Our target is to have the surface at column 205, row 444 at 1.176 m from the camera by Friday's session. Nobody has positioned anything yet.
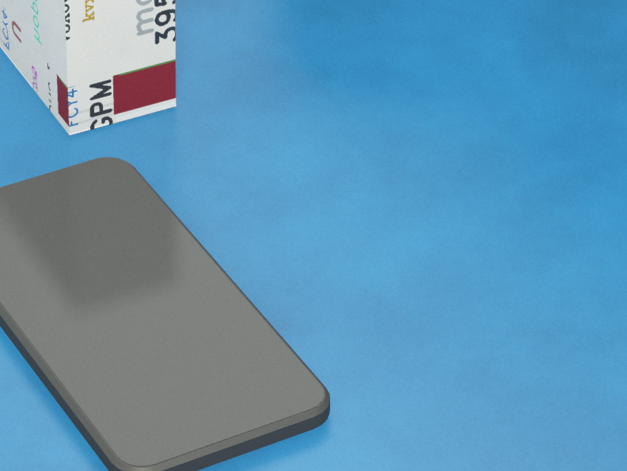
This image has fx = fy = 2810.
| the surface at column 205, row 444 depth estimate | 0.855 m |
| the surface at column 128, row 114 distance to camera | 1.004 m |
